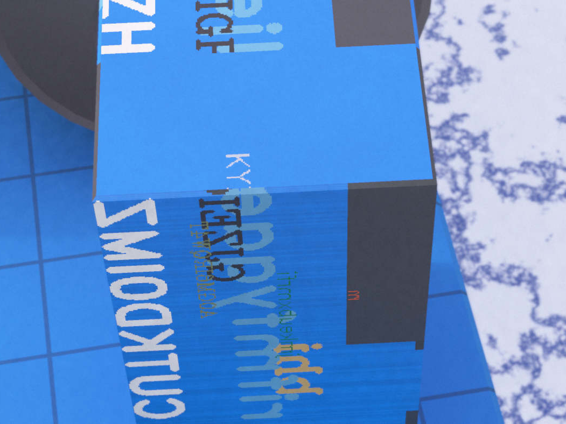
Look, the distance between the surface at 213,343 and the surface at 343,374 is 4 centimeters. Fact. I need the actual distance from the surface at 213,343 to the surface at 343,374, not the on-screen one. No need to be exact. 4 centimeters
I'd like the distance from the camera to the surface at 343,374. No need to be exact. 44 centimeters
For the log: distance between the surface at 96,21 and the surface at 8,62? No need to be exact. 6 centimeters
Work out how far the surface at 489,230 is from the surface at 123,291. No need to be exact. 147 centimeters
